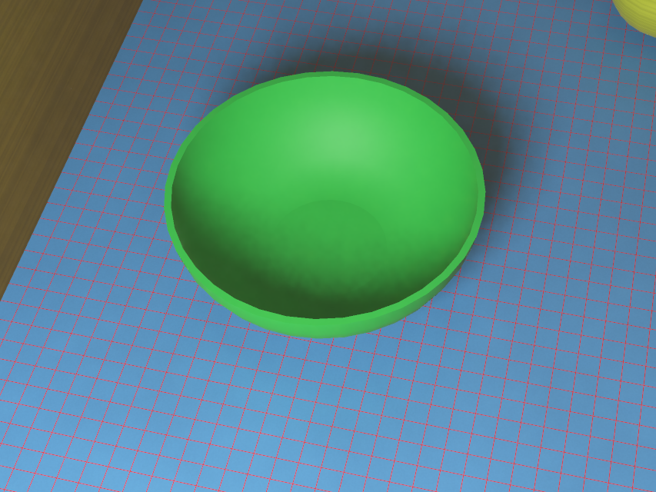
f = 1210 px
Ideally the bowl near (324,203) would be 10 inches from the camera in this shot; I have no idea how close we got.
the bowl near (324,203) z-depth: 22 inches
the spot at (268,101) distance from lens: 22 inches
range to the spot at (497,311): 21 inches
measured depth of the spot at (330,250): 21 inches
